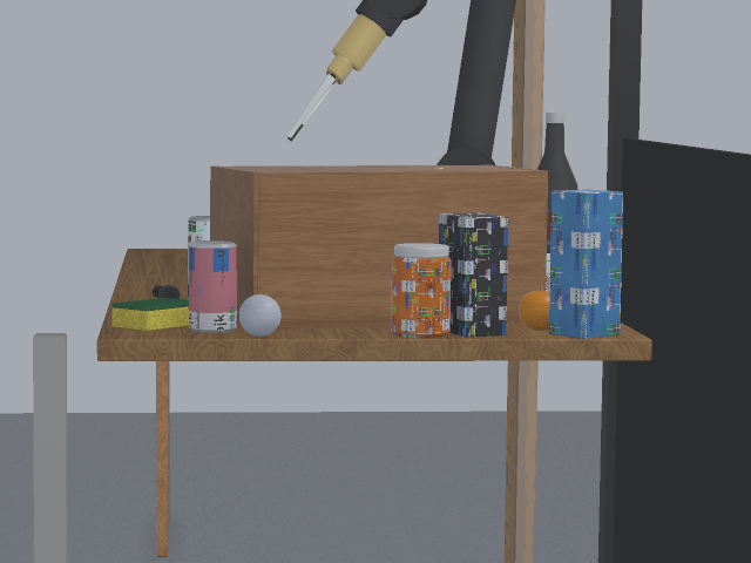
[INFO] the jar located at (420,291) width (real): 0.08 m
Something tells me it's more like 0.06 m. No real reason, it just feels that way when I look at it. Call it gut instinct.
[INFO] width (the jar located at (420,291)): 0.08 m
